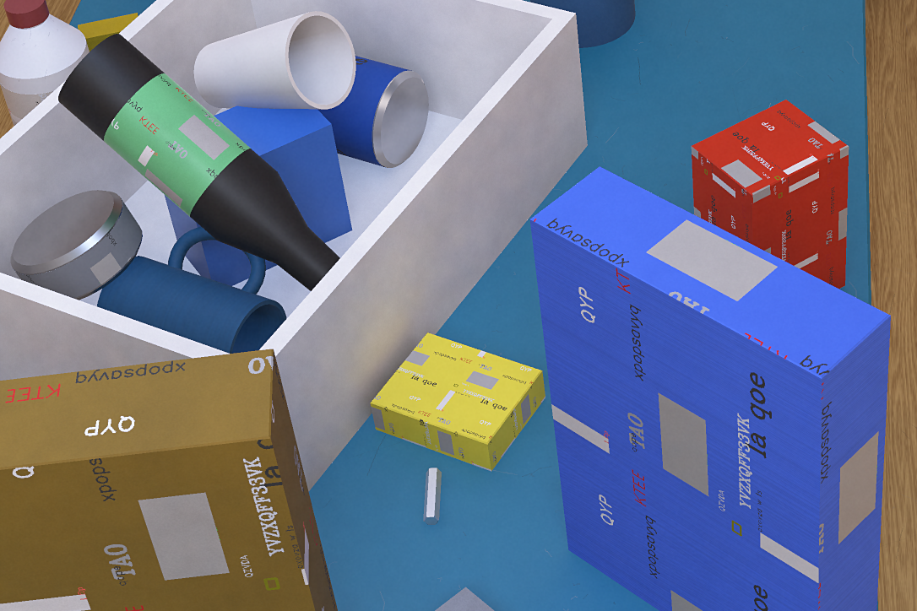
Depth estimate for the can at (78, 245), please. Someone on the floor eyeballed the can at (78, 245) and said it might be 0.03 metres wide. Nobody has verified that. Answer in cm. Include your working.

Physical size ≈ 8.2 cm
Opposite edges: (25, 281), (130, 211)
Apparent size = √((130 − 25)² + (281 − 211)²) = 126 px
Focal length ≈ 1960 px
Distance from the camera = focal length × physical size / apparent size = 1960 × 8.2 / 126 = 127.6 cm
